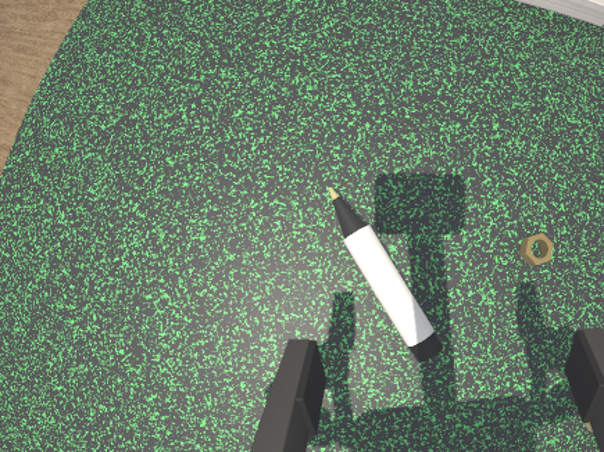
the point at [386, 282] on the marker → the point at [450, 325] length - 5 centimeters.
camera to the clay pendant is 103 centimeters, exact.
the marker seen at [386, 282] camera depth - 23 centimeters.
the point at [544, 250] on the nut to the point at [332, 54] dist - 20 centimeters.
